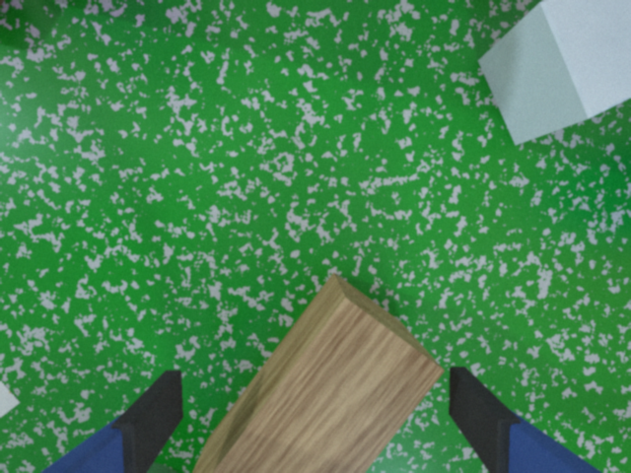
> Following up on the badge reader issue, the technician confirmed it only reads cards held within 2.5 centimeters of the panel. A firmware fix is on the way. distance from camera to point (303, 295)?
Estimated at 14.5 centimeters.
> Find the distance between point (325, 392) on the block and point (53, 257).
About 14.8 centimeters, straight-line.
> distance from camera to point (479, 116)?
Its depth is about 14.1 centimeters.
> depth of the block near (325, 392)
Around 9.9 centimeters.
